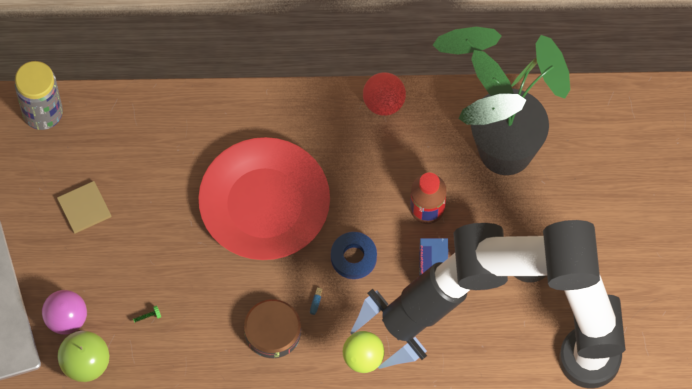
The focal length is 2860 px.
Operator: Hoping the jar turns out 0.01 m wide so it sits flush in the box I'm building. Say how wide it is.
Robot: I'd say 0.06 m.
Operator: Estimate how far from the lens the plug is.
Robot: Estimated at 4.33 m.
